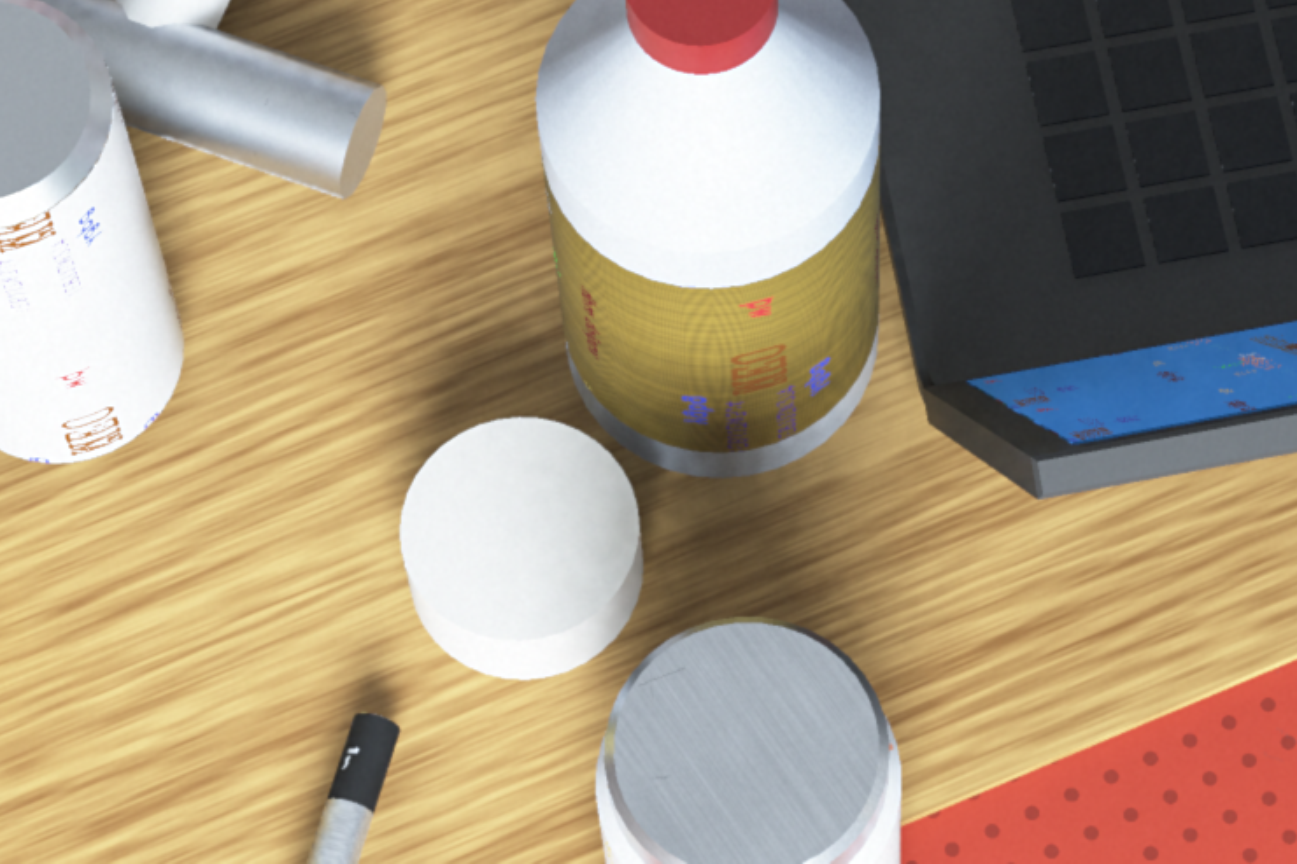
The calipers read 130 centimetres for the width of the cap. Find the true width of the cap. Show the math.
130 centimetres can't be right, so I'll go by the picture.
Depth: about 116.7 cm
Opposite edges: (404, 561), (638, 535)
Span in pixels = sqrt((638 - 404)^2 + (561 - 535)^2) = 235 px
Focal length: about 5440 px
Physical span = depth * span in pixels / focal length = 116.7 * 235 / 5440 = 5.0 cm
